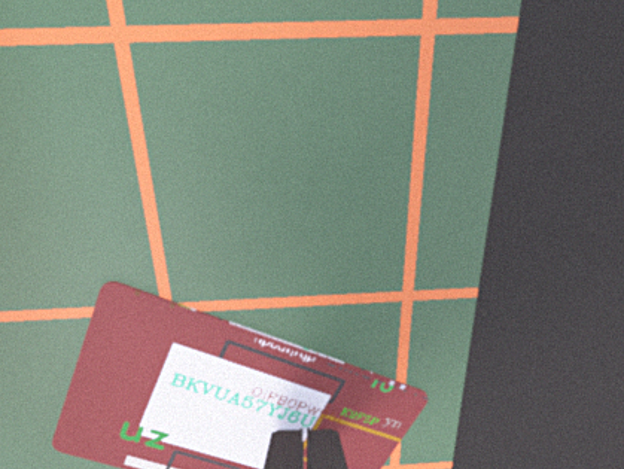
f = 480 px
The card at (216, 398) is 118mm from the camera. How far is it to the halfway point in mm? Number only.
59
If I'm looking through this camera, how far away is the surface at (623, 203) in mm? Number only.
109
